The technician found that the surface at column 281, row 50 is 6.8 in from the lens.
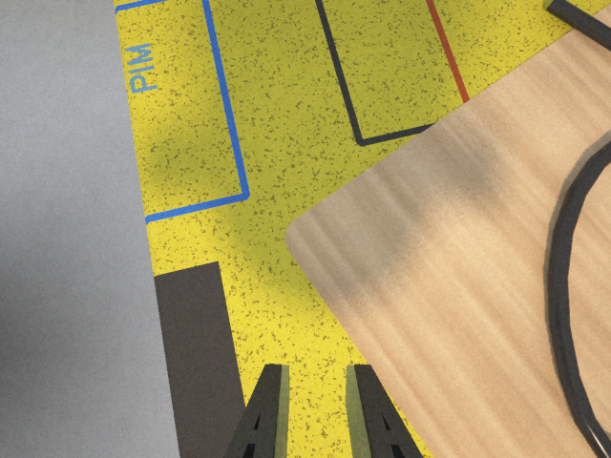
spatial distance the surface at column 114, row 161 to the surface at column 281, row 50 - 41.7 in.
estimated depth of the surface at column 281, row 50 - 6.8 in.
